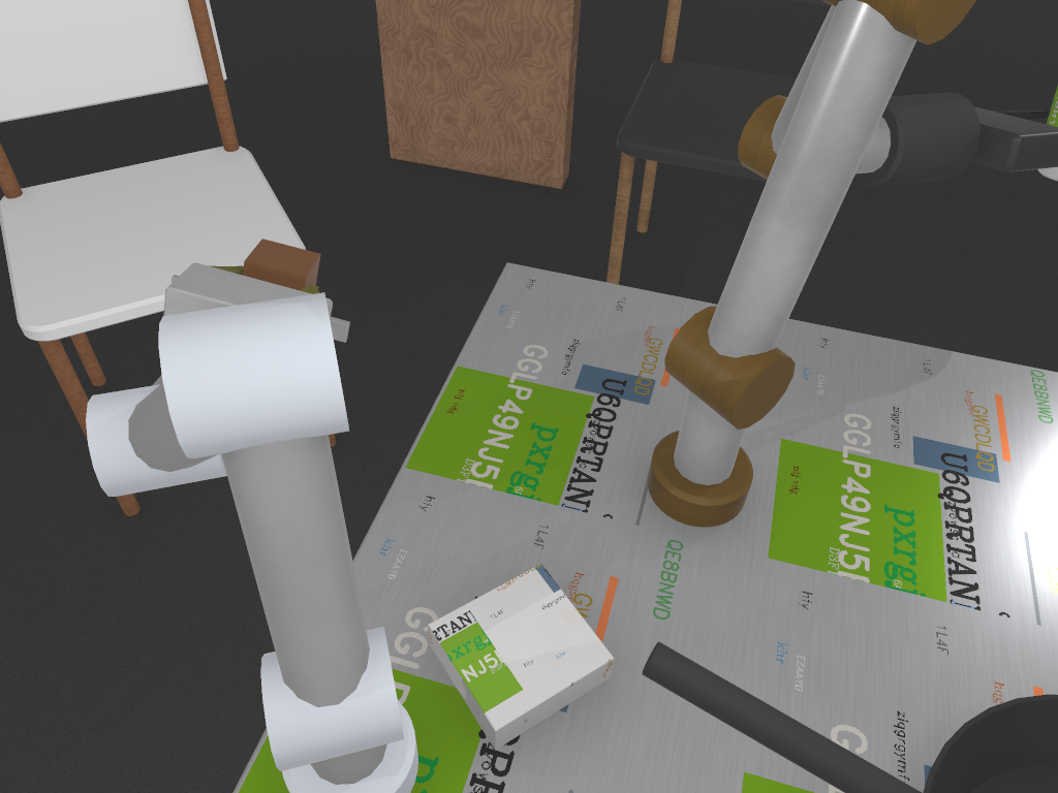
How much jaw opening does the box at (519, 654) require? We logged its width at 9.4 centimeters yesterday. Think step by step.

Real size ≈ 9.4 cm (your figure)
So the width is 9.4 cm.
